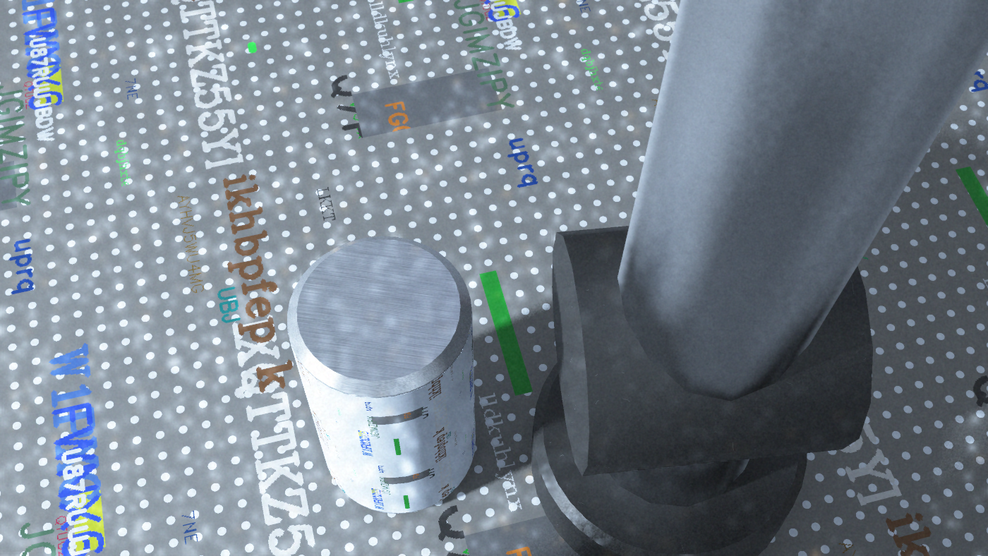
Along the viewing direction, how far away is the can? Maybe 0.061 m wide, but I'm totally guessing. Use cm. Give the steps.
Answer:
Actual span: about 6.3 cm
Edges: (300, 377), (472, 372)
Apparent span = sqrt((472 - 300)^2 + (377 - 372)^2) = 172 px
Focal length: about 1200 px
Depth = focal length * actual span / apparent span = 1200 * 6.3 / 172 = 44.0 cm
